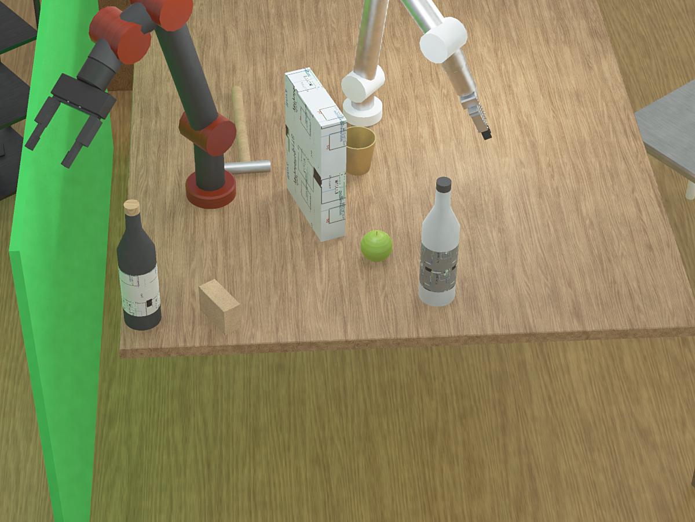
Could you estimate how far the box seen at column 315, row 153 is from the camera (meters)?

About 3.41 metres.

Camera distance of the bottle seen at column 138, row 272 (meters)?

About 3.22 metres.

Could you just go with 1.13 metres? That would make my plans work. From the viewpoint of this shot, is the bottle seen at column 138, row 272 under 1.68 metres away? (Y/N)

N.

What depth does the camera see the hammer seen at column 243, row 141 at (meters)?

About 3.76 metres.

